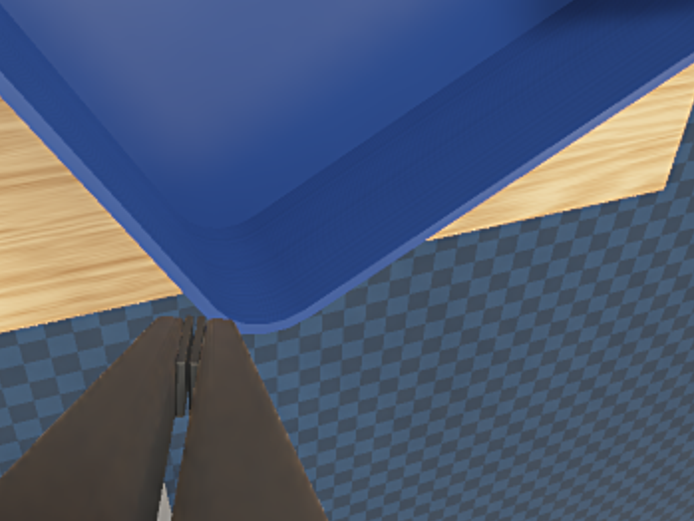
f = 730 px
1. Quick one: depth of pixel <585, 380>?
2171 mm
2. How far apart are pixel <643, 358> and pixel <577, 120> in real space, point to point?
2021 mm
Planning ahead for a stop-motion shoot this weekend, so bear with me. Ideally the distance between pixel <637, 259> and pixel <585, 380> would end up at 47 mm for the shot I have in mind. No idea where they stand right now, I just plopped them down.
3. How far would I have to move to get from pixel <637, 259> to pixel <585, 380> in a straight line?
416 mm
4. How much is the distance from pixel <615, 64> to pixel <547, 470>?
2199 mm
